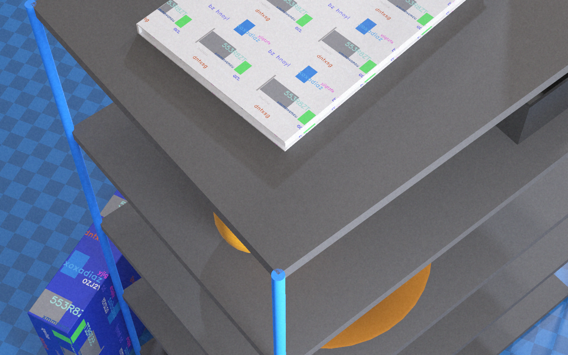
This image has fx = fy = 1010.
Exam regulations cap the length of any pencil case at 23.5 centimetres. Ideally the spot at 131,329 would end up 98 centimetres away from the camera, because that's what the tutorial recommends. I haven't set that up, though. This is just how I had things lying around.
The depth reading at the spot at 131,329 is 119.4 centimetres.
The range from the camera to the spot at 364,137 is 66.8 centimetres.
